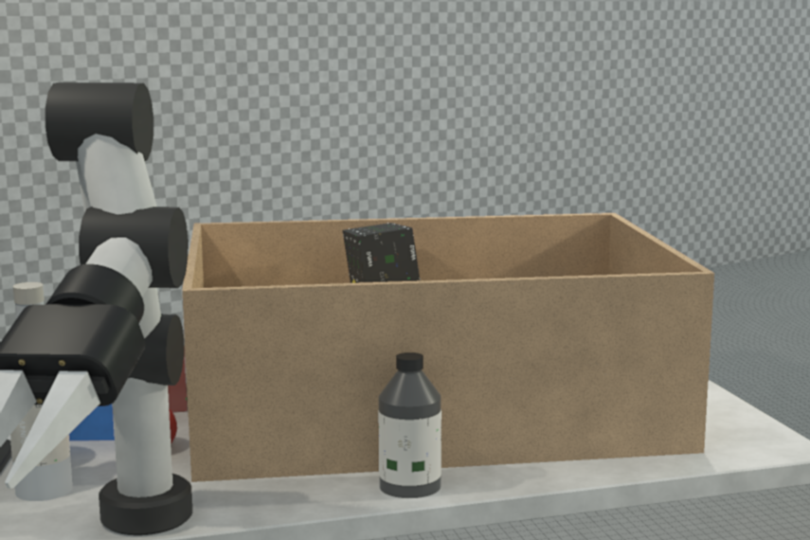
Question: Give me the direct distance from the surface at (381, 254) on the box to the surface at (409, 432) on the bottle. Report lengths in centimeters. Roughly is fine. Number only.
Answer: 27

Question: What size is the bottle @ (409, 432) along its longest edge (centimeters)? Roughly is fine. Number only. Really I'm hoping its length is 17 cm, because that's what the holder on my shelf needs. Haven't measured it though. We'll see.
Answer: 16

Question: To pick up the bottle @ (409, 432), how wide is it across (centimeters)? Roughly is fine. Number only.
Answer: 7

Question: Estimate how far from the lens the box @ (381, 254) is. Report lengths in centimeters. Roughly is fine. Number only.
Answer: 153

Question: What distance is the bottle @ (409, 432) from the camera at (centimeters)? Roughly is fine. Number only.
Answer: 135

